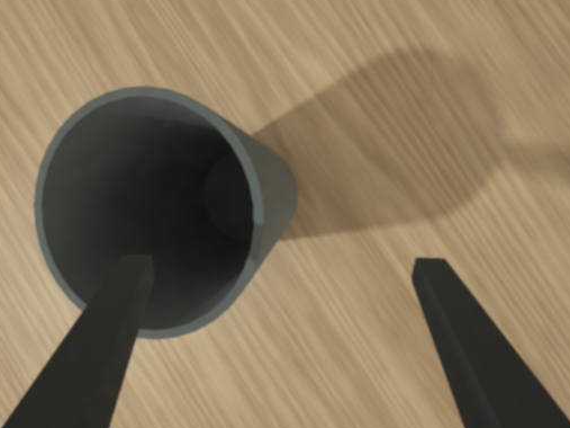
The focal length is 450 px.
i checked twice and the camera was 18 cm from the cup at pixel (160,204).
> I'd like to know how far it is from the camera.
18 cm
